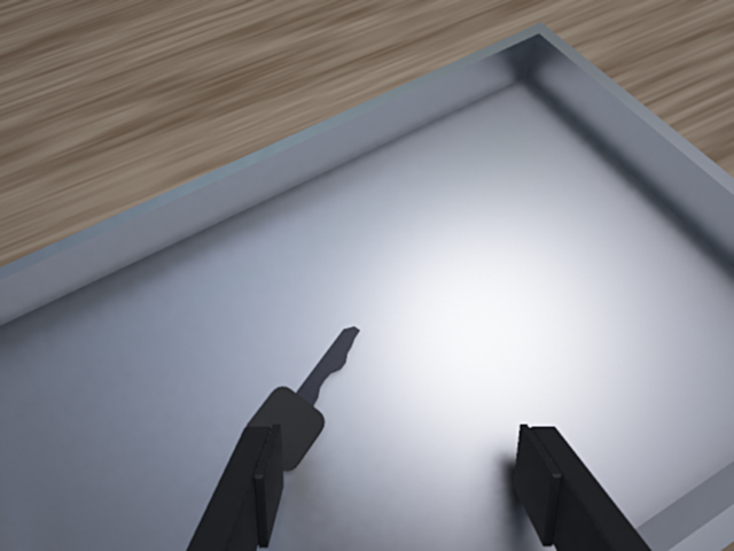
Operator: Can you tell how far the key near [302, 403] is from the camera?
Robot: 129 mm
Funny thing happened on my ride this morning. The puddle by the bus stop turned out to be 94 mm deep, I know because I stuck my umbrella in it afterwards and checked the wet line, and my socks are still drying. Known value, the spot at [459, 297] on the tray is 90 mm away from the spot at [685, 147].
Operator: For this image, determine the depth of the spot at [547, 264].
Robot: 145 mm
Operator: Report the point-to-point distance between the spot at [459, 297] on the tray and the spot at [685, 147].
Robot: 90 mm
